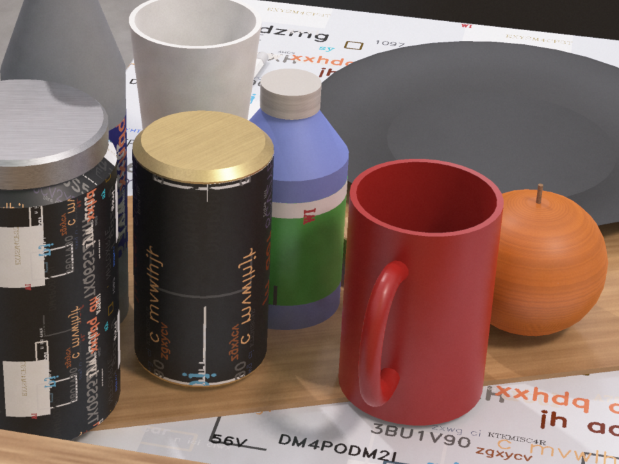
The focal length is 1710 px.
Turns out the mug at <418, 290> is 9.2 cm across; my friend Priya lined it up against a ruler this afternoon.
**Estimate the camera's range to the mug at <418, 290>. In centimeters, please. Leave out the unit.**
102.6

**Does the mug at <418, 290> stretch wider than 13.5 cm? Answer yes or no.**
No

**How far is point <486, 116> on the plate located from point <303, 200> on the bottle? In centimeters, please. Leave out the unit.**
36.4

